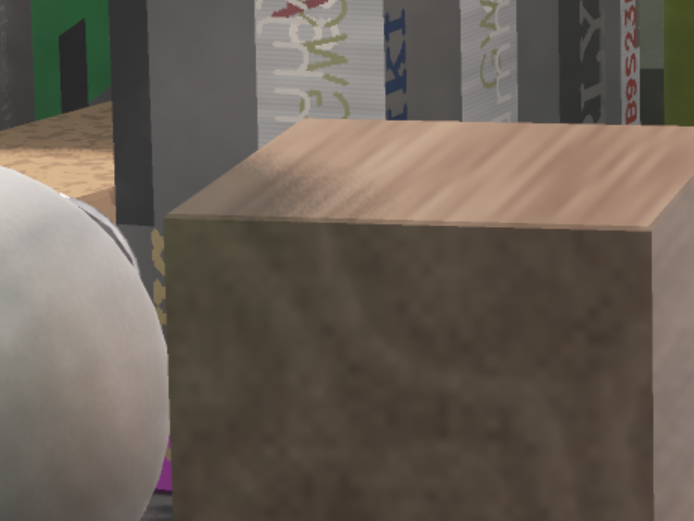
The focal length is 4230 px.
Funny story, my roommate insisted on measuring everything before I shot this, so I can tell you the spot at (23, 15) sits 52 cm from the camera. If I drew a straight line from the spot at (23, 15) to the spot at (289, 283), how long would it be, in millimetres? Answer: 201 mm
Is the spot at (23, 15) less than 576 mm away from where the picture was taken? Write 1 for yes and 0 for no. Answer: 1
